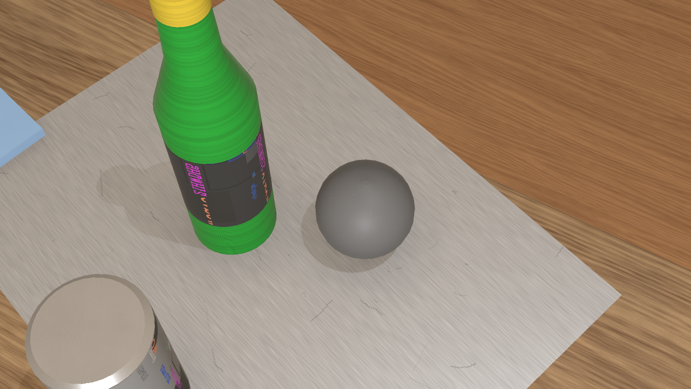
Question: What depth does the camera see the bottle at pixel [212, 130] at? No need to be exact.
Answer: Close to 47 centimetres.

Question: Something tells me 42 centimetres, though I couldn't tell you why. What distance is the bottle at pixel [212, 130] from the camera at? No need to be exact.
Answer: The camera is 47 centimetres from the bottle at pixel [212, 130].

